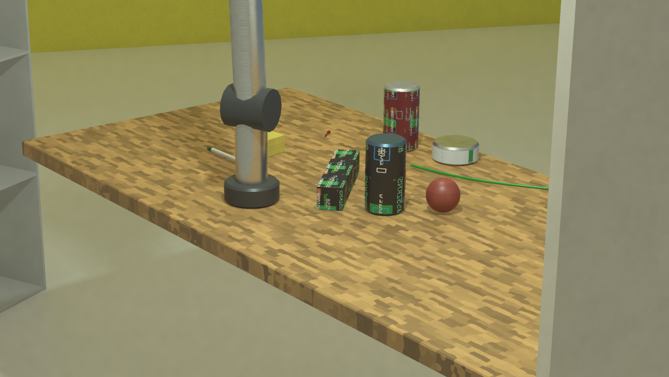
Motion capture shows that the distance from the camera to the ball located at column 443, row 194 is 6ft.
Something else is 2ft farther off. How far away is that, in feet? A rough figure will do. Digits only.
8

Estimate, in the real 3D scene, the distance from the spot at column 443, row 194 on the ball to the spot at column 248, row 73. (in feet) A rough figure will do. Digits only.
1

